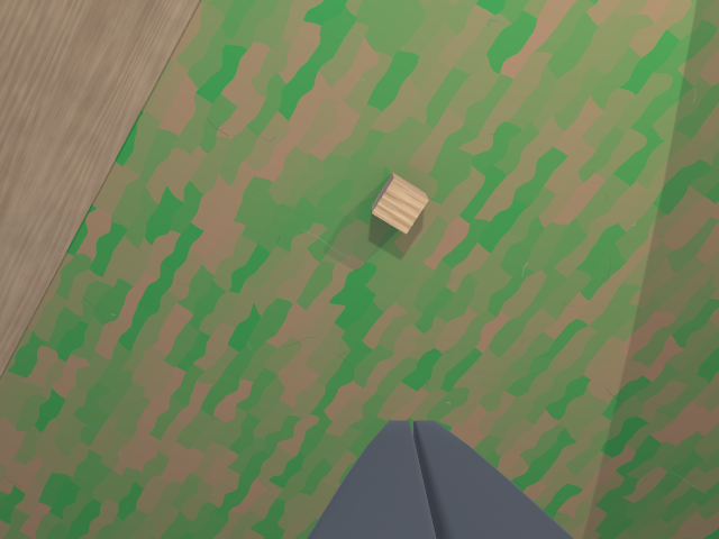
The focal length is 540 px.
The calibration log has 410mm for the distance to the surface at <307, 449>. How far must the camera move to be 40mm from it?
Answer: 370mm
